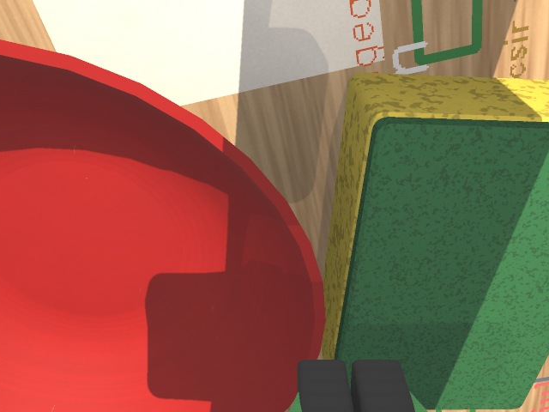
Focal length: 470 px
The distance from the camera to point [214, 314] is 17.6 cm.
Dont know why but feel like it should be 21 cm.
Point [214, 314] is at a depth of 17.6 cm.
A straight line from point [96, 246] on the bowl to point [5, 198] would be 3.2 cm long.
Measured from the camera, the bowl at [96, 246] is 16.6 cm away.
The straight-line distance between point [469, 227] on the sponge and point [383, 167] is 3 cm.
